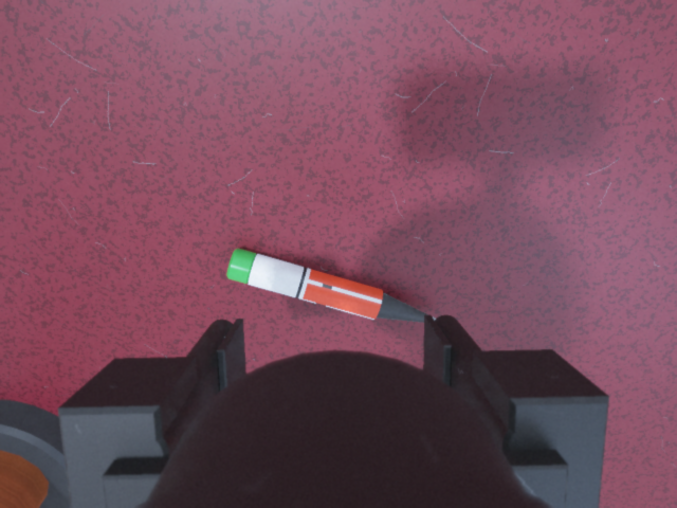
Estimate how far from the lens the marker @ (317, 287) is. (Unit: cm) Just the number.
21.4
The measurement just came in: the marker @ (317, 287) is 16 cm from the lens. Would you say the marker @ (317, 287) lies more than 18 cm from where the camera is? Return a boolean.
false
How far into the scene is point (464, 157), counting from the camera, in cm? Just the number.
14.5
